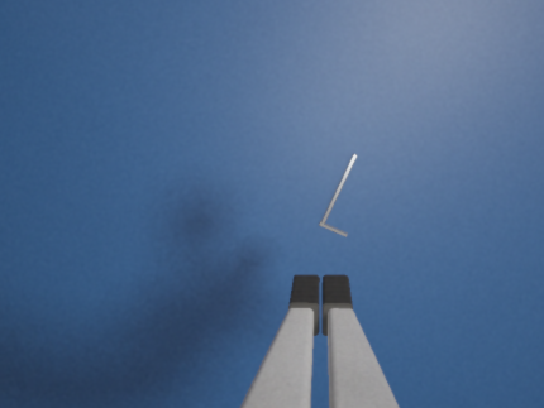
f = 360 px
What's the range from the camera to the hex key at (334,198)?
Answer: 27.9 centimetres
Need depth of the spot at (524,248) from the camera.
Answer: 26.8 centimetres
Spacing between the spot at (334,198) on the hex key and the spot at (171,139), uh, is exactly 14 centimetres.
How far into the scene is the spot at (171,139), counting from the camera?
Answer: 29.7 centimetres
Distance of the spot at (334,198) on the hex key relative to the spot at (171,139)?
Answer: 14 centimetres
